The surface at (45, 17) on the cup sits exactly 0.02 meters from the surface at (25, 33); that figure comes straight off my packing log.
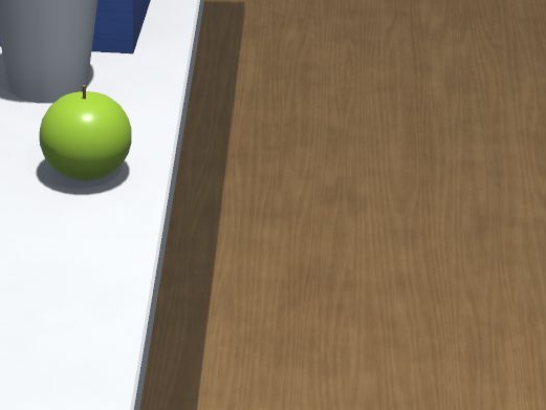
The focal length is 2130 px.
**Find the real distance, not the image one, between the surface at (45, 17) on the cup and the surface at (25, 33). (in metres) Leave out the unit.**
0.02

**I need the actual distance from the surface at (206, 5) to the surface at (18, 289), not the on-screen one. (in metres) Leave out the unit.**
2.21

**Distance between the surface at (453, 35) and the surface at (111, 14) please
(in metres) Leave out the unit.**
1.89

